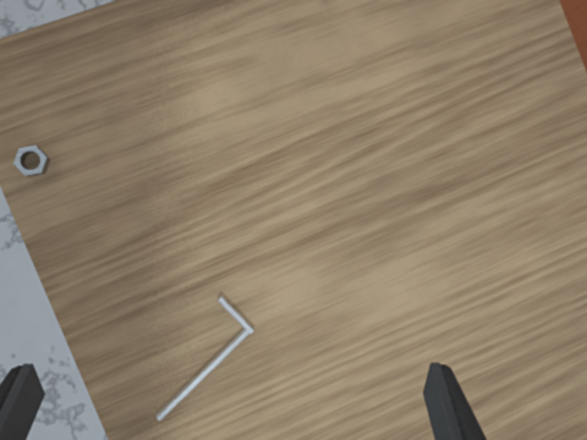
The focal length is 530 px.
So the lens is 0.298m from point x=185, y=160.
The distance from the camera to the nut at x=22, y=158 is 0.281m.
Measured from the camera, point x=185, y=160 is 0.298m away.
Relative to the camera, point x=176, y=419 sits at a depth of 0.295m.
